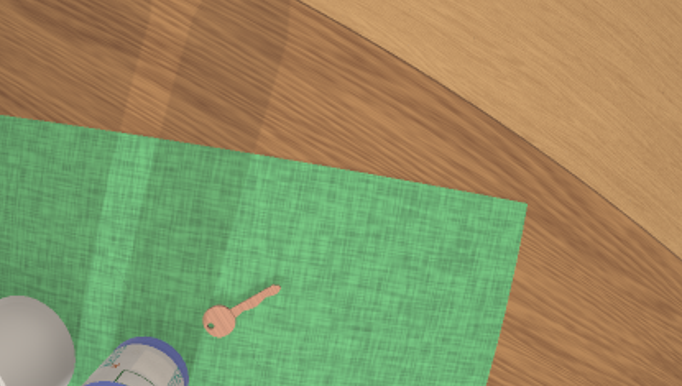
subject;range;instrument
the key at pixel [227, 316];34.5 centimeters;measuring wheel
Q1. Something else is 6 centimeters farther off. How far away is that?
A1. 40.5 centimeters

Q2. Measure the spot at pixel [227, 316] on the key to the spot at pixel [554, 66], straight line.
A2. 128.2 centimeters

